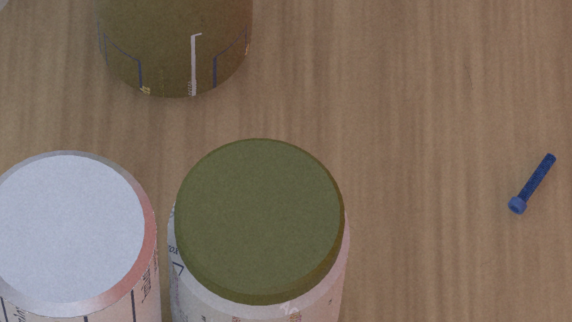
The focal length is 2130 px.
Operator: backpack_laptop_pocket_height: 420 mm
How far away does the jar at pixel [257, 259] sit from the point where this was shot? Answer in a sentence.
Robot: Measured from the camera, the jar at pixel [257, 259] is 790 mm away.
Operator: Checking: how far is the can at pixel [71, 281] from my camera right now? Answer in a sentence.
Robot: The distance between the lens and the can at pixel [71, 281] is 758 mm.
